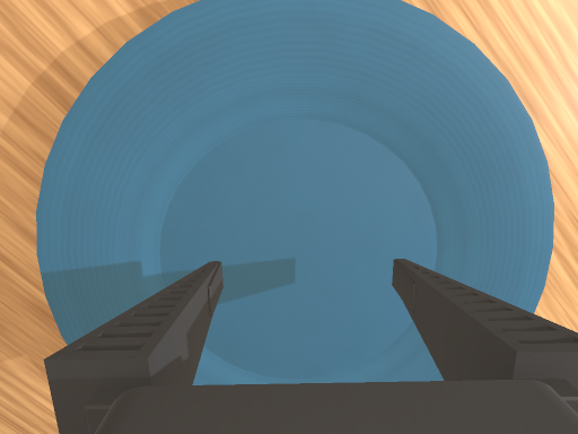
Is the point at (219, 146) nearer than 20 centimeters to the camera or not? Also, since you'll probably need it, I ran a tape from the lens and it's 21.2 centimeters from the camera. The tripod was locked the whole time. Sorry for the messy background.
no
